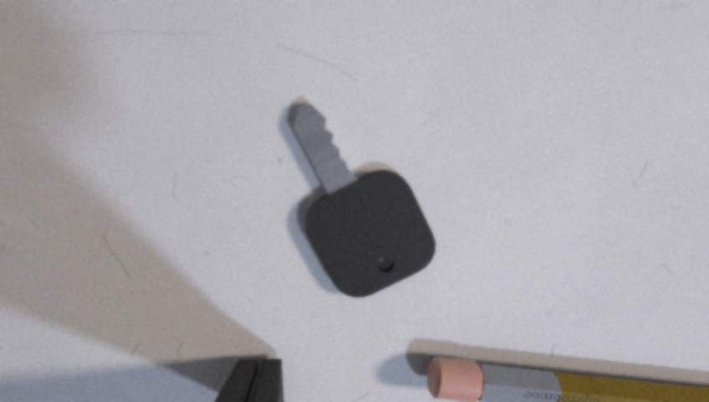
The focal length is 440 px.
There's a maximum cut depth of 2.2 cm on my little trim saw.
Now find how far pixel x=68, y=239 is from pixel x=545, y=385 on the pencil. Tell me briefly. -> Close to 12 cm.
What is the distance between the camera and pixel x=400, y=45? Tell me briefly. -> Looks like 9.7 cm.
